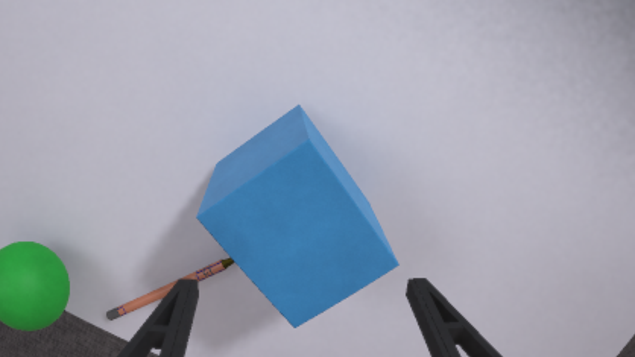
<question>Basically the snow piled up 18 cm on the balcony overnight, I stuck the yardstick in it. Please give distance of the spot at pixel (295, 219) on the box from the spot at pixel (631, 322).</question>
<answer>About 40.2 cm</answer>
